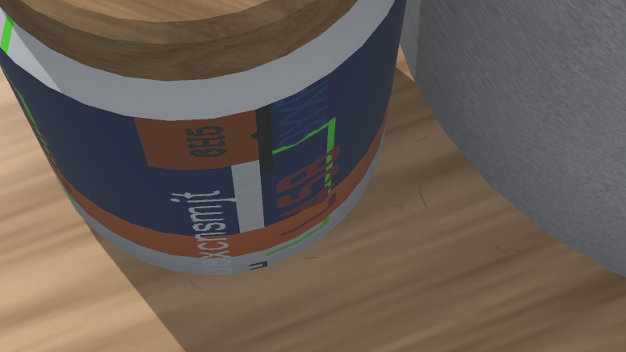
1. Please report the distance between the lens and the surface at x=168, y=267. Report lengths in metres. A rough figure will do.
around 0.25 metres
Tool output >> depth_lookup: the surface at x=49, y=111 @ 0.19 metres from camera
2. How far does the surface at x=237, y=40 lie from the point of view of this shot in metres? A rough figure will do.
around 0.16 metres
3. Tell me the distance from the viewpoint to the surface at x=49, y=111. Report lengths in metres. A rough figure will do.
0.19 metres
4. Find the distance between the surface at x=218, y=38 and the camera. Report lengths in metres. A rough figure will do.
around 0.16 metres
